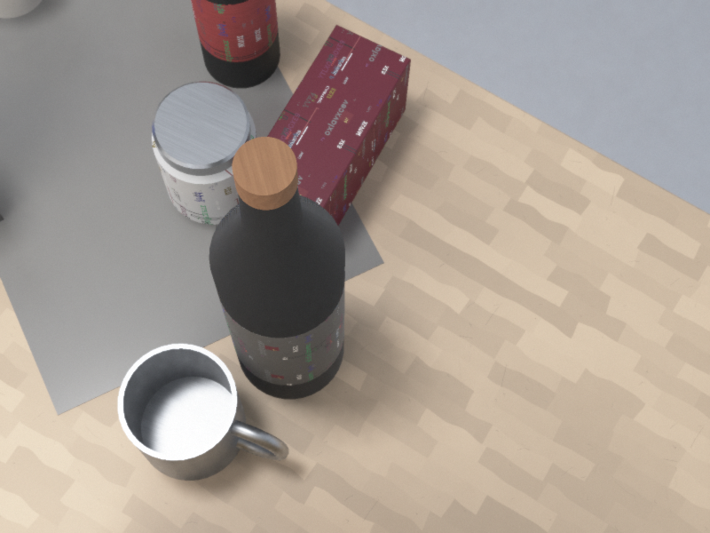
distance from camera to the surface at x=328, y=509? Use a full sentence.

The surface at x=328, y=509 is at a depth of 77.3 cm.

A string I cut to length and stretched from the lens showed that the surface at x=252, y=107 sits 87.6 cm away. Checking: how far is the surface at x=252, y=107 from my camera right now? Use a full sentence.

In camera coordinates, the surface at x=252, y=107 has a depth of 87.6 cm.

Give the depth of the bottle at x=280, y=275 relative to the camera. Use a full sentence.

The bottle at x=280, y=275 sits 59.8 cm from the camera.

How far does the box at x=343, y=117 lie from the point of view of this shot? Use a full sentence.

The camera is separated from the box at x=343, y=117 by 78.8 cm.

